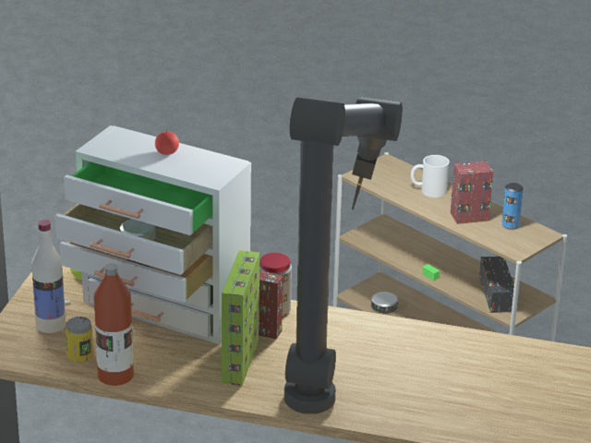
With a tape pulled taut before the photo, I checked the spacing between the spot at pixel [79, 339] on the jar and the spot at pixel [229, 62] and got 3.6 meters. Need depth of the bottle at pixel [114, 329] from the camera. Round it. 3.9 meters
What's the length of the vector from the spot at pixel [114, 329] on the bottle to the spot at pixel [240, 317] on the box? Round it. 0.3 meters
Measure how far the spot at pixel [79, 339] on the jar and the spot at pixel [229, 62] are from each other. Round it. 3.6 meters
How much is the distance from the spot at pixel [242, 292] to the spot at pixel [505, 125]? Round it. 3.3 meters
